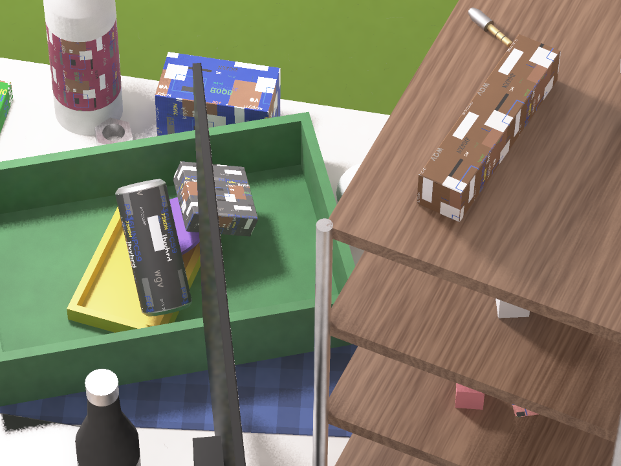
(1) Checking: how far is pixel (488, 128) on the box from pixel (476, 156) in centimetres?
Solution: 3 centimetres
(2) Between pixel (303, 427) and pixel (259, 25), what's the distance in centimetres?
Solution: 66 centimetres
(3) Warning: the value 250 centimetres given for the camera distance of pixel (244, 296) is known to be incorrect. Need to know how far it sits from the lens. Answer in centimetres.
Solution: 269 centimetres
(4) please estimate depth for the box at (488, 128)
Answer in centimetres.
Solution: 222 centimetres
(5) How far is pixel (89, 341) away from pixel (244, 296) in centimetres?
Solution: 20 centimetres
